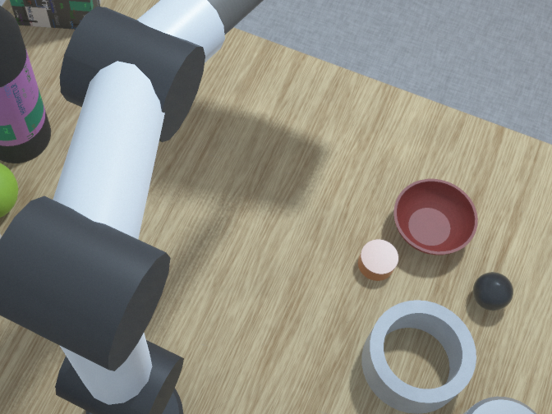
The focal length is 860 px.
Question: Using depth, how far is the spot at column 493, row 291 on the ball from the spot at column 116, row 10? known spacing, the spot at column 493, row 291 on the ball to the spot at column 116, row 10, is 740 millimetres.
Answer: 740 millimetres.

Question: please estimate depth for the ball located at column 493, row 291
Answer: 1182 millimetres.

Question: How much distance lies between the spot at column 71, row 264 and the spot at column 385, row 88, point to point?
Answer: 879 millimetres.

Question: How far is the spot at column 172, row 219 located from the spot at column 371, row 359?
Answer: 352 millimetres.

